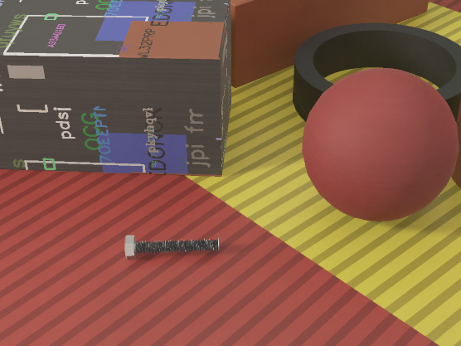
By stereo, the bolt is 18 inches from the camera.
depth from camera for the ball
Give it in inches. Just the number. 16.7
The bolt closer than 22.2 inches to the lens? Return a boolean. true
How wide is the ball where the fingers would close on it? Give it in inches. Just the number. 3.4
